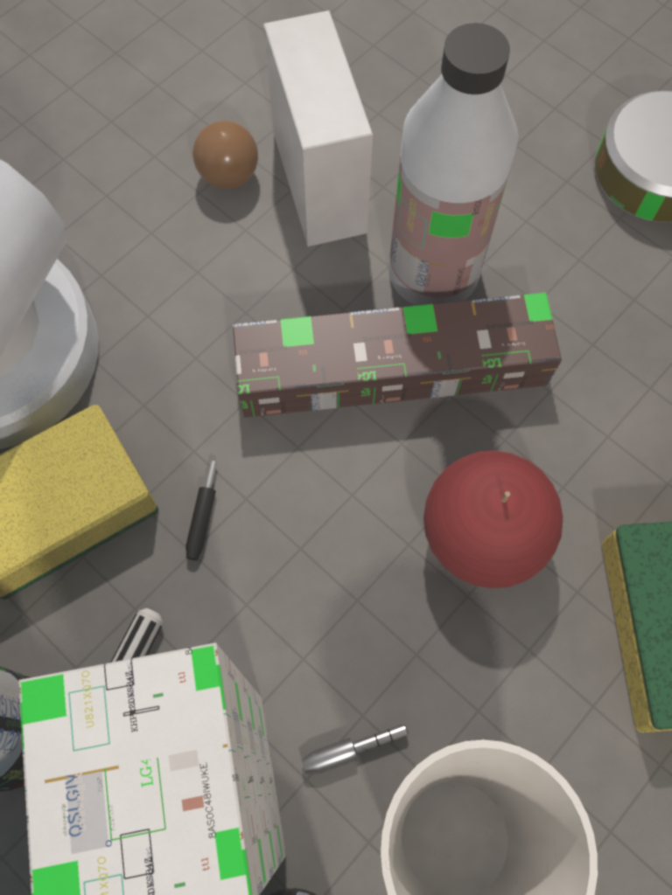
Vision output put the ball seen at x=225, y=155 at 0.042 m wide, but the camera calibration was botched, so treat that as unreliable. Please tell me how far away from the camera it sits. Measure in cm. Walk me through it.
Actual size ≈ 4.1 cm
Opposite edges: (192, 154), (257, 154)
Size in pixels = 257 - 192 = 65 px
Focal length ≈ 880 px
Depth = focal length · actual size / size in pixels = 880 · 4.1 / 65 = 55.5 cm
